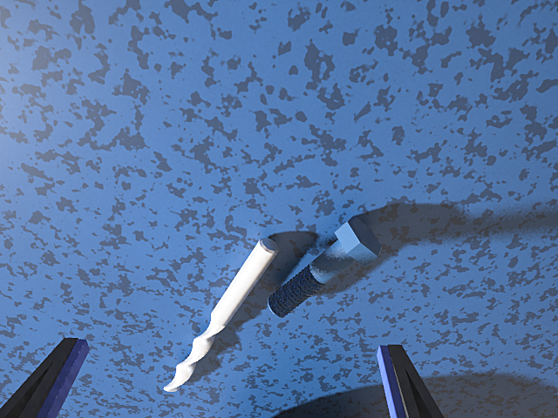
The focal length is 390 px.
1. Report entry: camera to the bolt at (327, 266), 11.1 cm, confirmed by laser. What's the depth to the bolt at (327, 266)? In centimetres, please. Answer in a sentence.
The bolt at (327, 266) has a depth from the camera of 11.1 cm.
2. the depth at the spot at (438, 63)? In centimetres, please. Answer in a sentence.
The spot at (438, 63) is at a depth of 9.1 cm.
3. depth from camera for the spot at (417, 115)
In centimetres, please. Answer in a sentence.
Measured from the camera, the spot at (417, 115) is 9.8 cm away.
